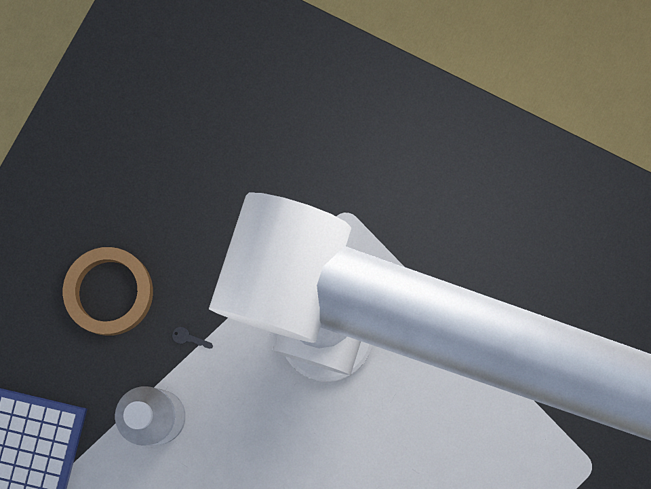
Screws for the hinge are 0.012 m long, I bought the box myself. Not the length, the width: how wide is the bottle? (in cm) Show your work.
Depth ~ 134.7 cm
Opposite edges: (150, 387), (150, 444)
Size in pixels = 444 - 387 = 57 px
Focal length ~ 1200 px
Actual size = depth * size in pixels / focal length = 134.7 * 57 / 1200 = 6.4 cm
